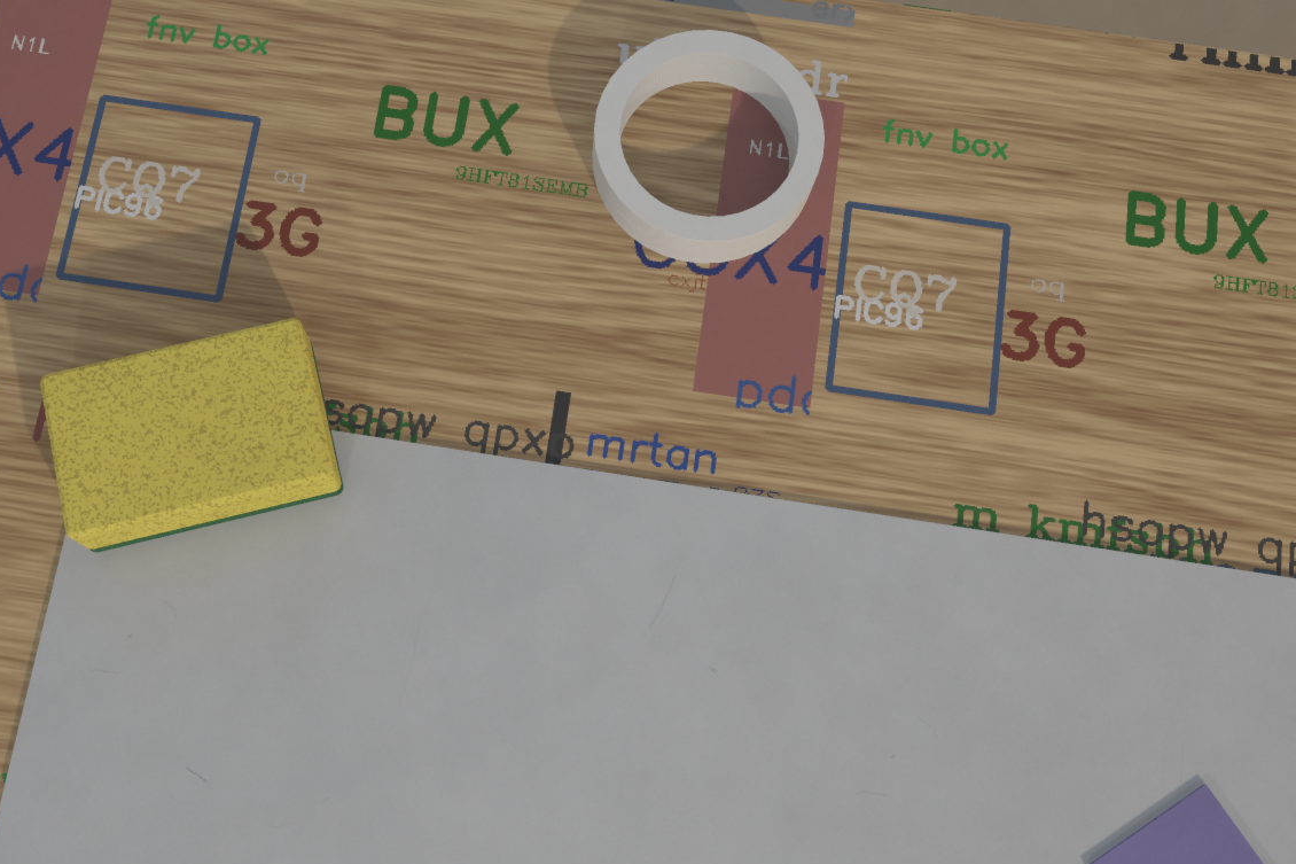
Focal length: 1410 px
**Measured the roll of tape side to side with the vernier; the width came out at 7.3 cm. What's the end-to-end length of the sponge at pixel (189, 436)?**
It's 8.1 cm long.

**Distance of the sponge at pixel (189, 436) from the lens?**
Depth: 41.7 cm.

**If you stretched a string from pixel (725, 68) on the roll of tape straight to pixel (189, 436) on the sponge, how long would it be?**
21 cm

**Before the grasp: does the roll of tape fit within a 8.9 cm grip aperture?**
yep

